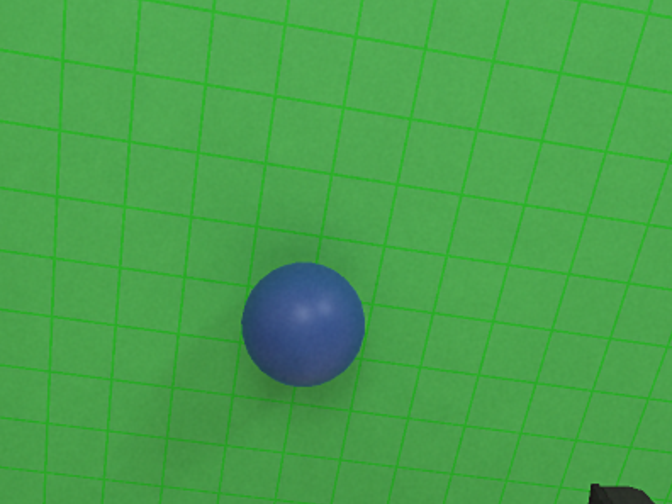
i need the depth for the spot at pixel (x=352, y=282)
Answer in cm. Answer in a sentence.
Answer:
It's about 23 centimetres away.
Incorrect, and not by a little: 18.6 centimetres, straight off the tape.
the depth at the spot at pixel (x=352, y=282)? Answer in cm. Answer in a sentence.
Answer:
The camera is 18.6 centimetres from the spot at pixel (x=352, y=282).
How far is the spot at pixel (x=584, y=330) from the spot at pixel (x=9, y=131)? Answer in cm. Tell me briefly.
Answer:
Straight line: 16.8 centimetres.
